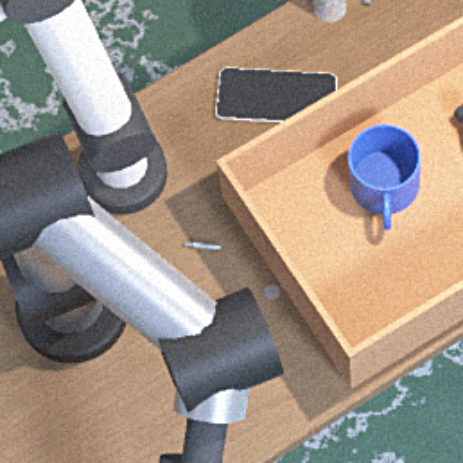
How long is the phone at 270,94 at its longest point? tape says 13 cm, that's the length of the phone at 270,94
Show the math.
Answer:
Real size ≈ 13.0 cm (from the question)
There's nothing to calculate: the length is 13.0 cm.
